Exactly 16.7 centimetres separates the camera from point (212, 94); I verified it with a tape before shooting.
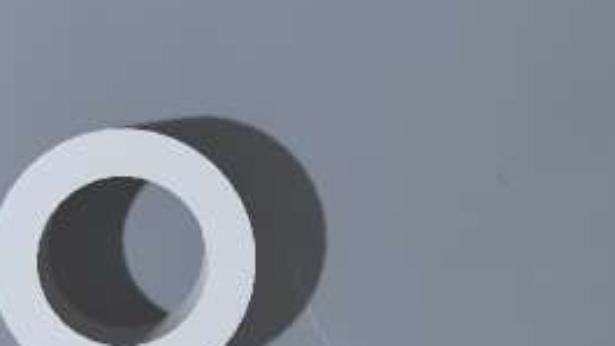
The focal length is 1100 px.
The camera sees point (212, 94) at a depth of 16.7 centimetres.
